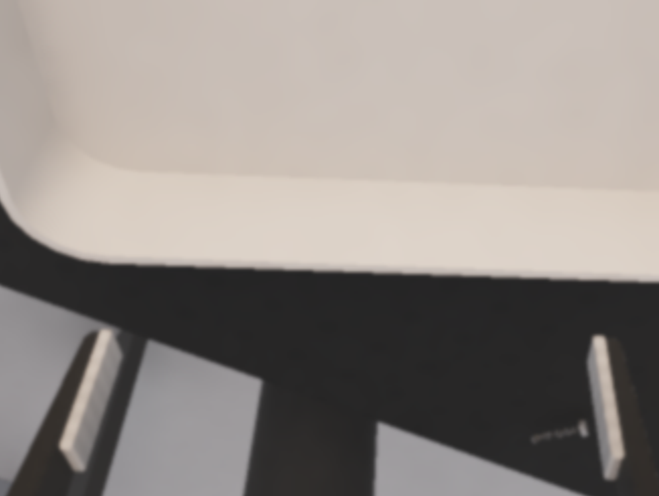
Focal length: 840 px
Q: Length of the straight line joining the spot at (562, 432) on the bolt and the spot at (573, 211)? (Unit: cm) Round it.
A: around 16 centimeters
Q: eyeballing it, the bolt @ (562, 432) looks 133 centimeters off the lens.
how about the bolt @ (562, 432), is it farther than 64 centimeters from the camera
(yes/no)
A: no
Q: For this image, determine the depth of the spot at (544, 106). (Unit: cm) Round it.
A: around 26 centimeters
